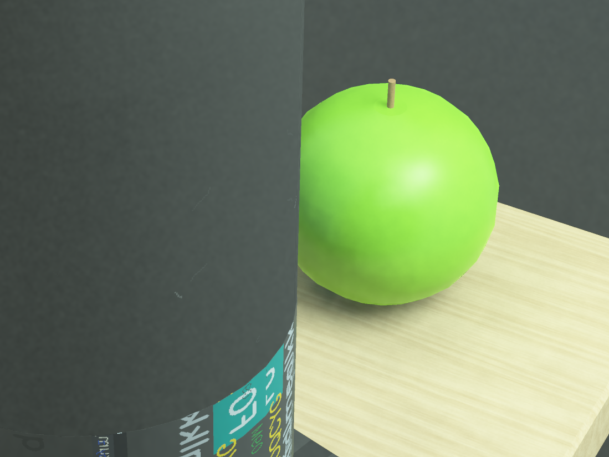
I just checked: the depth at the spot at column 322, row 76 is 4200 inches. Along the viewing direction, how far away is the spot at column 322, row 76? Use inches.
Roughly 39.4 inches. The 4200 inches figure must have the wrong number or unit.
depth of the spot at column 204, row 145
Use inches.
12.3 inches
